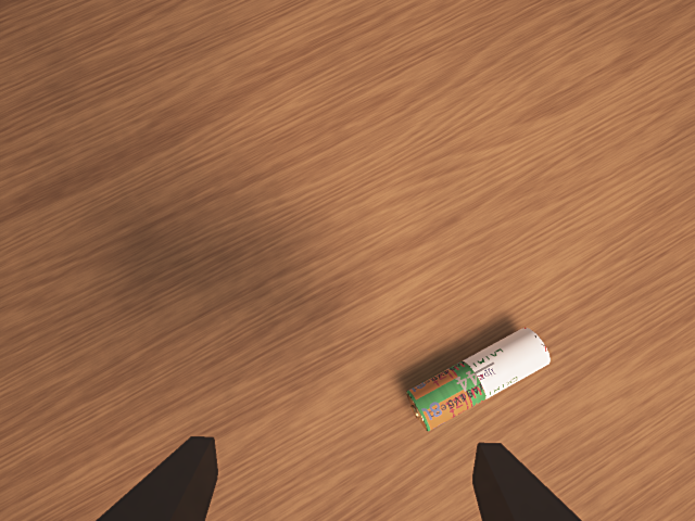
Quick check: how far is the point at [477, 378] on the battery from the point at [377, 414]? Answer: 54 mm
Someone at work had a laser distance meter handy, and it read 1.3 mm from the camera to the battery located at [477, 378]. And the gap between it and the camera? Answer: It looks closer to 207 mm, so I'd double-check that 1.3 mm.
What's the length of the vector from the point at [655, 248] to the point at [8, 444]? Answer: 354 mm
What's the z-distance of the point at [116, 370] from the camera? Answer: 219 mm
